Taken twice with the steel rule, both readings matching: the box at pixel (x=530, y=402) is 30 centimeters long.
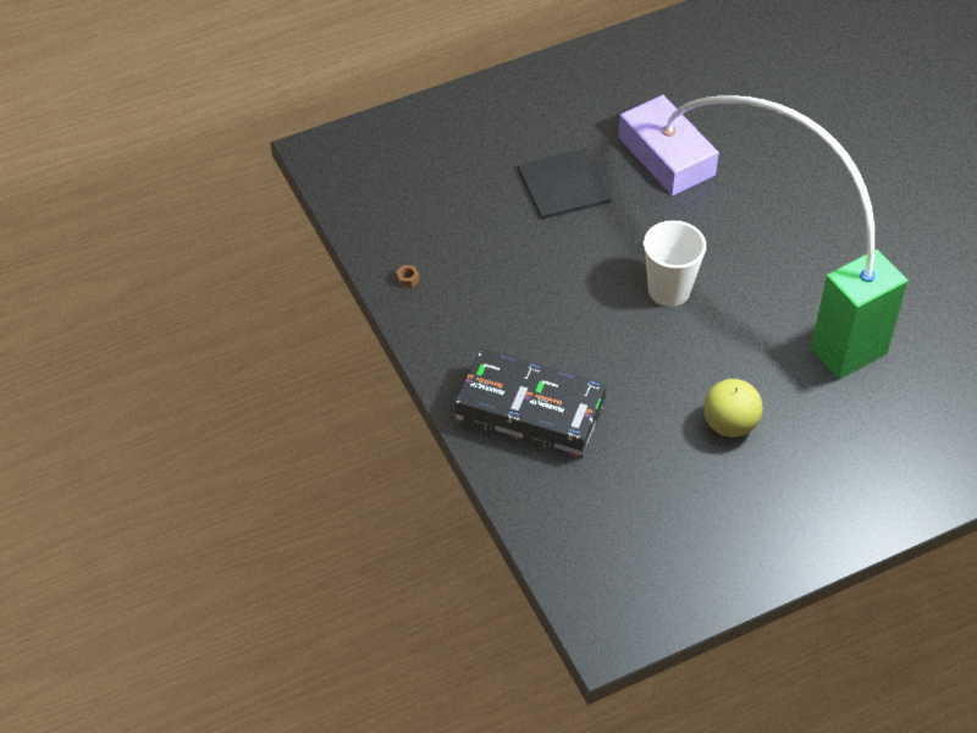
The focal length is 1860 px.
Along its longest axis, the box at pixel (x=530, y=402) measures 30 centimeters.
